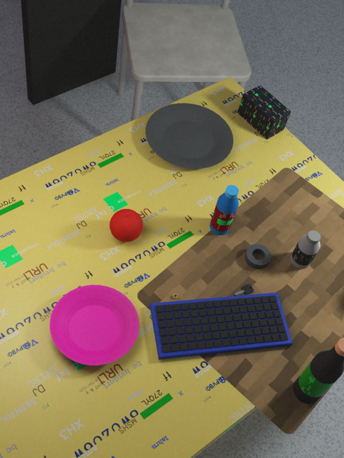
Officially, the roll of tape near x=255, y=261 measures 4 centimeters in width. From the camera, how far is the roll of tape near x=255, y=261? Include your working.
Real size: about 4.0 cm (from the question)
Edges: (246, 250), (268, 262)
Apparent size = sqrt((268 - 246)^2 + (262 - 250)^2) = 25 px
Focal length: about 620 px
Depth = focal length * real size / apparent size = 620 * 4.0 / 25 = 99.2 cm
